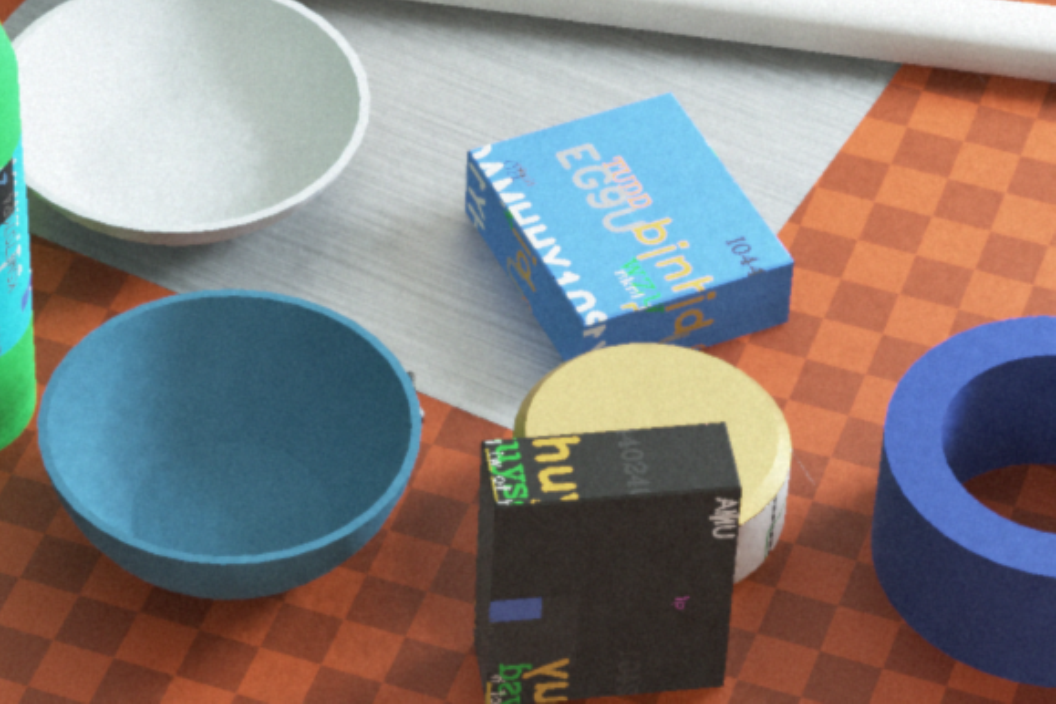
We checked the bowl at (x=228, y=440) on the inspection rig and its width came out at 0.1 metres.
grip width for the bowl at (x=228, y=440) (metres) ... 0.1
